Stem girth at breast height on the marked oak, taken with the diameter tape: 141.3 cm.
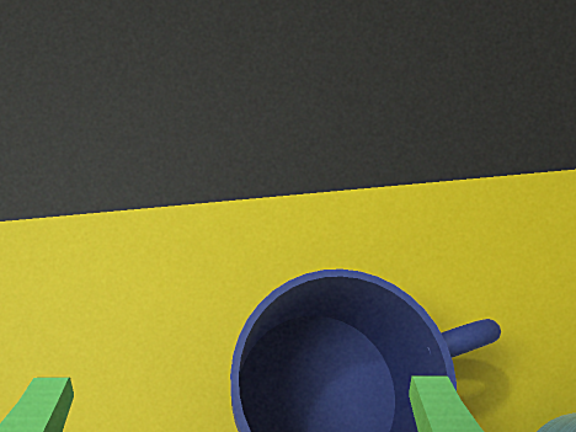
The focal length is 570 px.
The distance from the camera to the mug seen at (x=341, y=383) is 28.1 cm.
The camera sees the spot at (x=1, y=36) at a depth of 34.3 cm.
